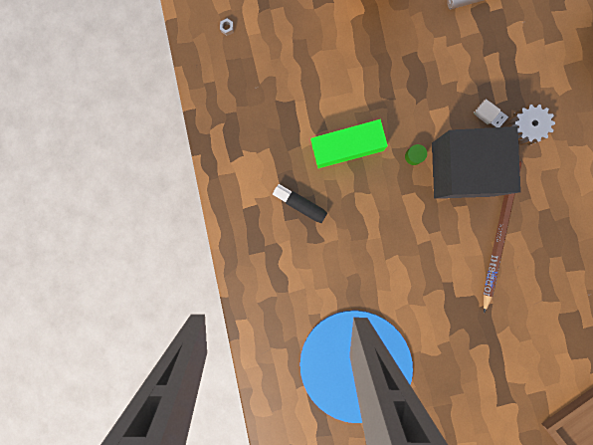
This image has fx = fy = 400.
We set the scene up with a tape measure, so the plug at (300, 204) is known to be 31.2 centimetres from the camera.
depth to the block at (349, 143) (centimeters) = 30.1
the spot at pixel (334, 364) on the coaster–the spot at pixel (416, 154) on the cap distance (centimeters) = 17.4
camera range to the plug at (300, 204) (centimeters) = 31.2
